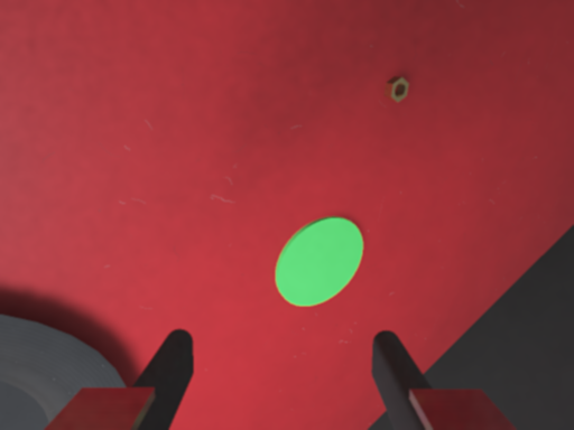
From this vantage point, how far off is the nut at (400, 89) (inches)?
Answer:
11.5
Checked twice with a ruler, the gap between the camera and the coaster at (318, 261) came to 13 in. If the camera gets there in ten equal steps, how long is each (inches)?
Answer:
1.3
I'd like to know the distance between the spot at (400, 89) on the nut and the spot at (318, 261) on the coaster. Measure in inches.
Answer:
6.3
